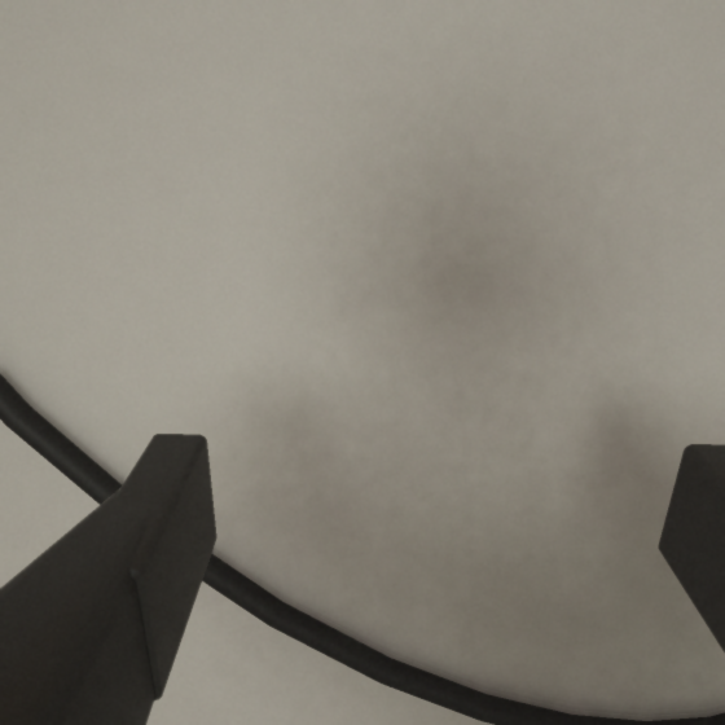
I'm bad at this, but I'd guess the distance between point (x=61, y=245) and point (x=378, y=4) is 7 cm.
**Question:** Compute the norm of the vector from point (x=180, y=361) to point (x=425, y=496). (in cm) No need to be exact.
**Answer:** Between point (x=180, y=361) and point (x=425, y=496), the distance is 6 cm.

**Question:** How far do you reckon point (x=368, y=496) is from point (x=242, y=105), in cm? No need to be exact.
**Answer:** Between point (x=368, y=496) and point (x=242, y=105), the distance is 9 cm.

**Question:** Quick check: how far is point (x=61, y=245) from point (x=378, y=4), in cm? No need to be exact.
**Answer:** A straight line from point (x=61, y=245) to point (x=378, y=4) would be 8 cm long.

